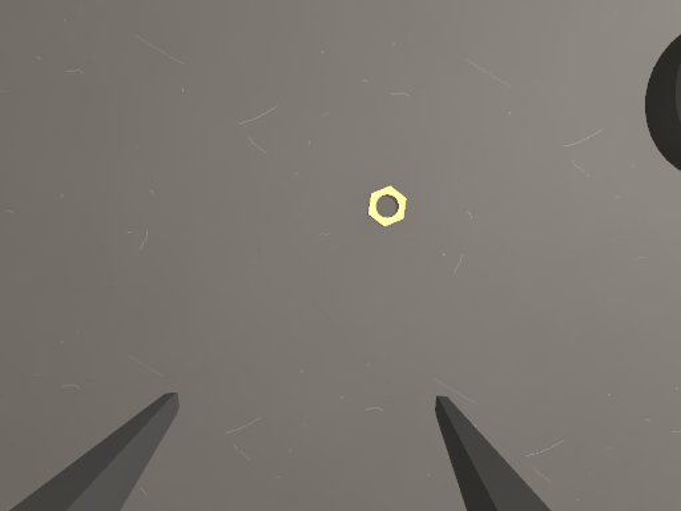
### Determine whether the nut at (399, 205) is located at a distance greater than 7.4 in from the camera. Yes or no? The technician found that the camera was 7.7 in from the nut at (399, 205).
yes

